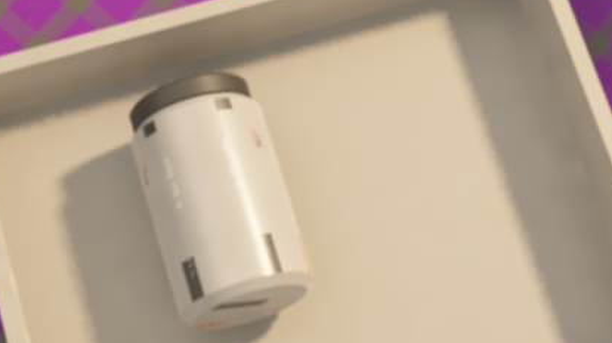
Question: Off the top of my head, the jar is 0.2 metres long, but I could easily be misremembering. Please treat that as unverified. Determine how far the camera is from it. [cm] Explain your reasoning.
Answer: Physical size ≈ 15.6 cm
Edges: (180, 80), (253, 319)
Apparent size = √((253 - 180)² + (319 - 80)²) = 250 px
Focal length ≈ 2080 px
Distance from the camera = focal length × physical size / apparent size = 2080 × 15.6 / 250 = 129.8 cm
